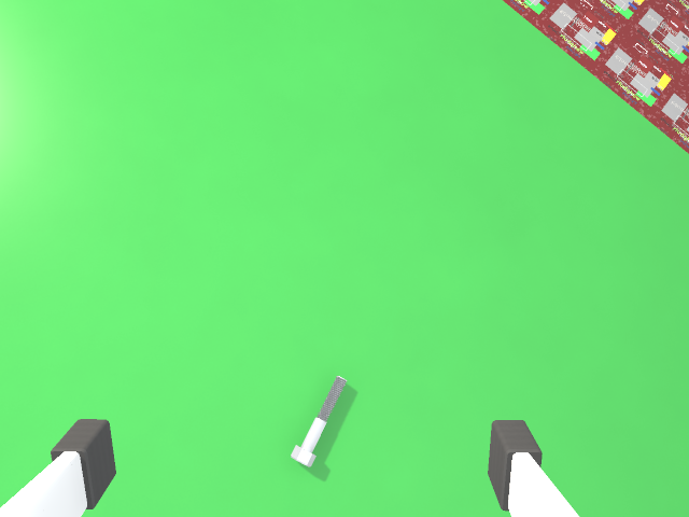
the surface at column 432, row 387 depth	27.7 cm
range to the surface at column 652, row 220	32.8 cm
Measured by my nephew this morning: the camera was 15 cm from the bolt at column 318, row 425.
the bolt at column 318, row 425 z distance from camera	15 cm
